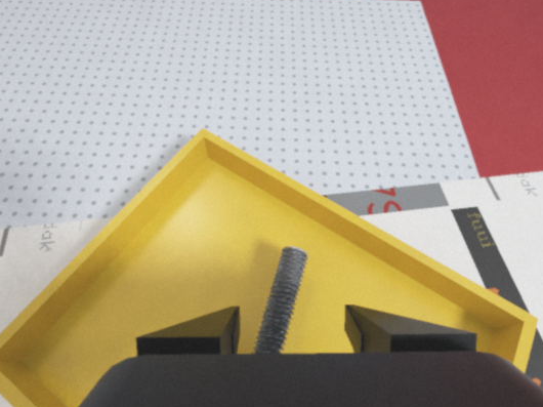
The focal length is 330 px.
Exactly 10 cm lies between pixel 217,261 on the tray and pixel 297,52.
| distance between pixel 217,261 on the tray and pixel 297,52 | 10 cm |
